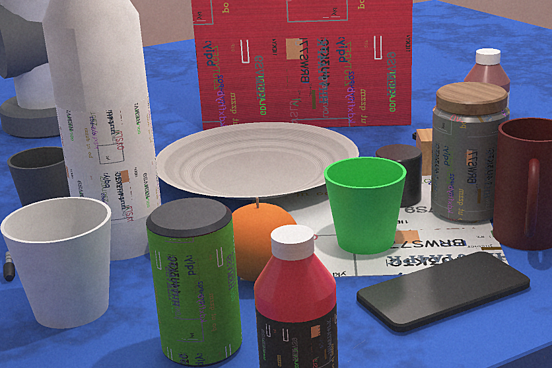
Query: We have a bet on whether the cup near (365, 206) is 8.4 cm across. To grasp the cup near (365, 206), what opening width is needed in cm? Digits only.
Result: 7
